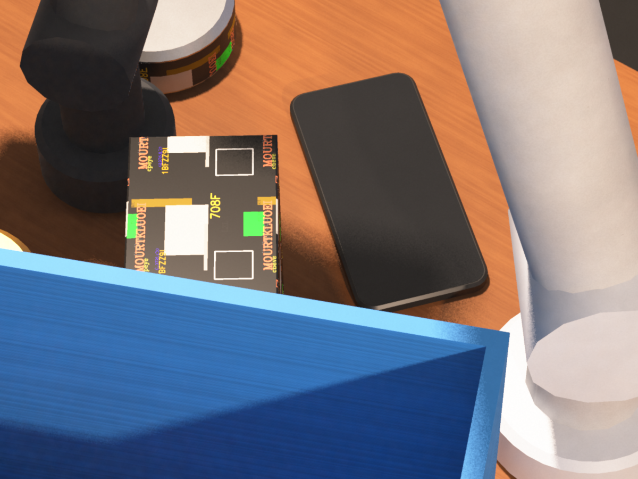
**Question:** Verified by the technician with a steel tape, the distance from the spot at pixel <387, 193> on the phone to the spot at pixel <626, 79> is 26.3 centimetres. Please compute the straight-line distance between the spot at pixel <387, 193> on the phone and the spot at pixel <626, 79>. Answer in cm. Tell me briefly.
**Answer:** 26.3 centimetres

